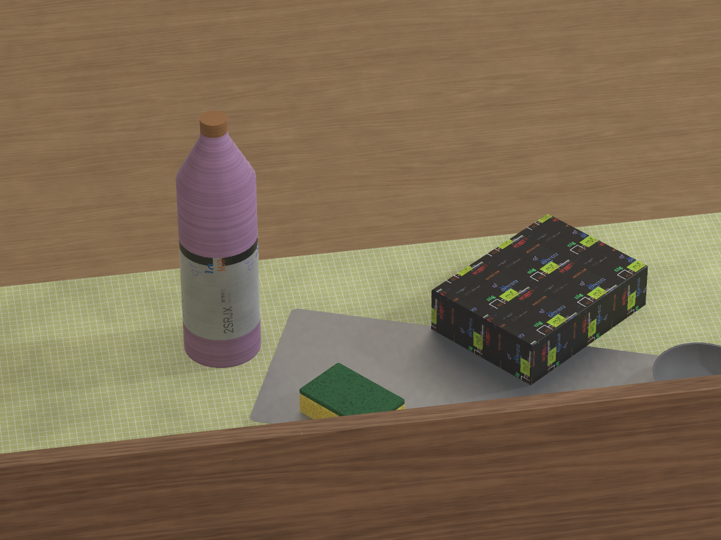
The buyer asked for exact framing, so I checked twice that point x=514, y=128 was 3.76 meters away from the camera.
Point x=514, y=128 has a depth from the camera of 3.76 meters.
